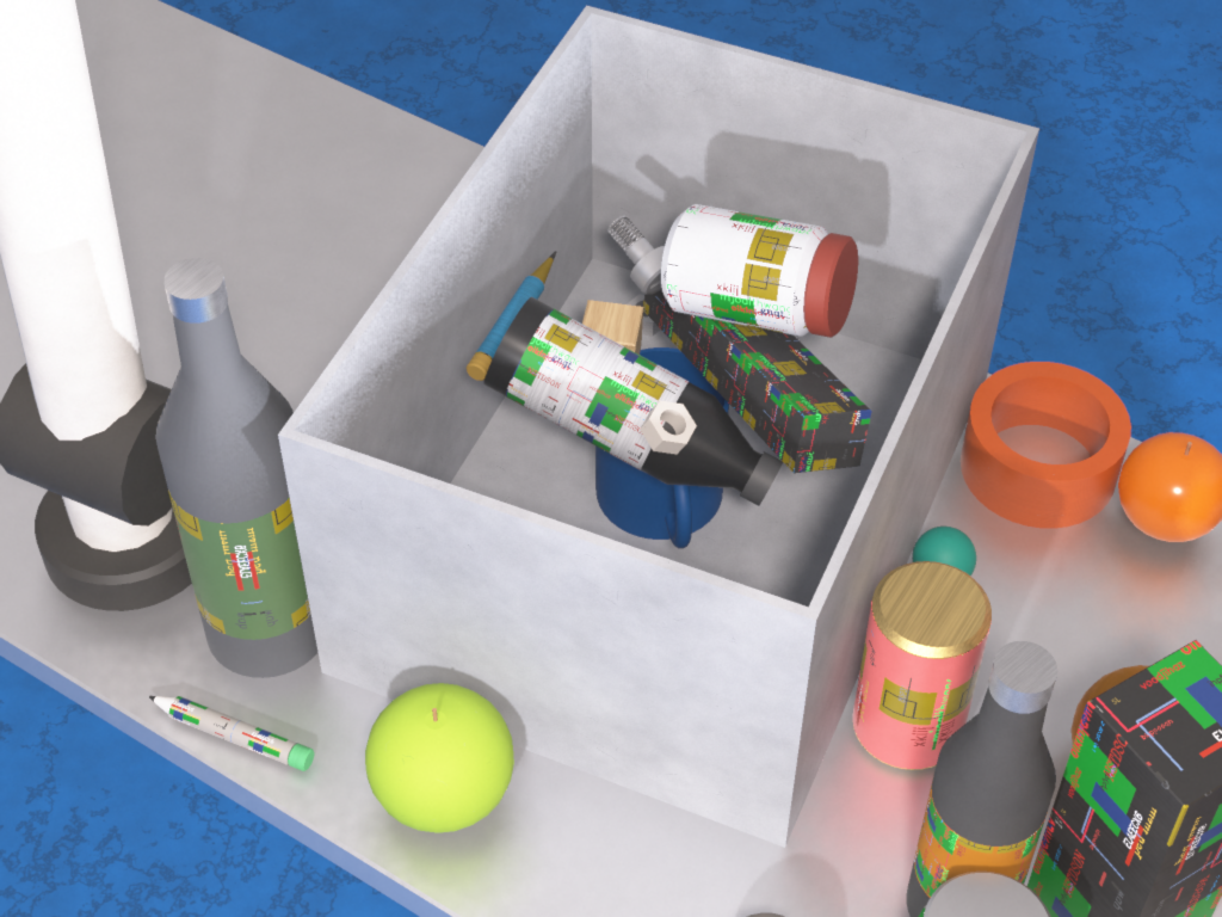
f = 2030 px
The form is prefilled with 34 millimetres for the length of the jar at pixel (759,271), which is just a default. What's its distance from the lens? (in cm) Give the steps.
Actual span ≈ 11.6 cm
Opposite edges: (663, 252), (854, 289)
Span in the image = √((854 − 663)² + (289 − 252)²) = 195 px
Depth = focal length × actual span ÷ span in the image = 2030 × 11.6 ÷ 195 = 120.8 cm
